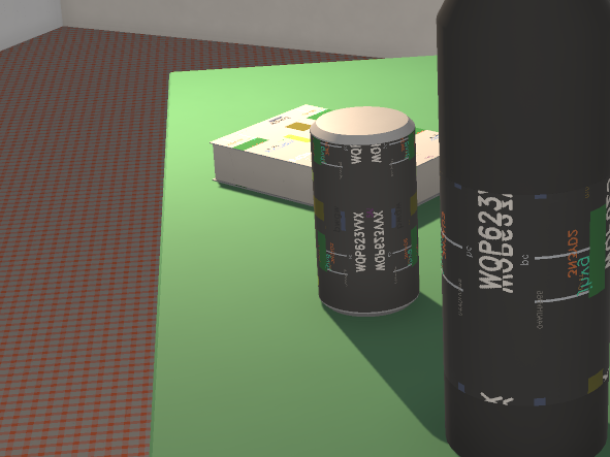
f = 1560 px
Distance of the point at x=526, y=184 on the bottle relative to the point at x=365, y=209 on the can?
approx. 0.23 m
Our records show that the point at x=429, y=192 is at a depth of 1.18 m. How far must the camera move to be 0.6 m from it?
0.58 m
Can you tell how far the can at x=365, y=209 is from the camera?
approx. 0.96 m
